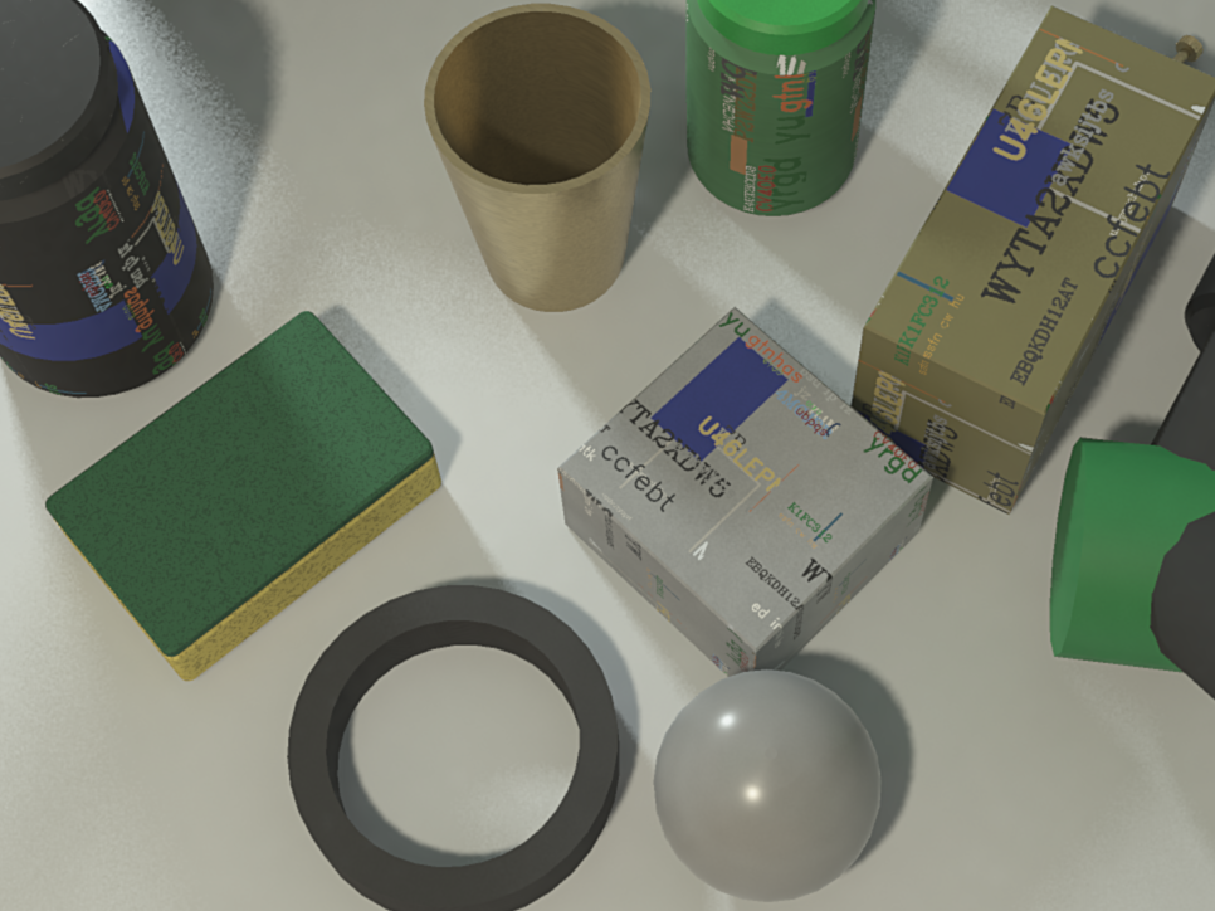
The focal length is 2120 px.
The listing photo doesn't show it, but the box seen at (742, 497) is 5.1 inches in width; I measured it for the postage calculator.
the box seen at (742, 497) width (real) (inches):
5.1
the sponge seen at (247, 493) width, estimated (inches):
4
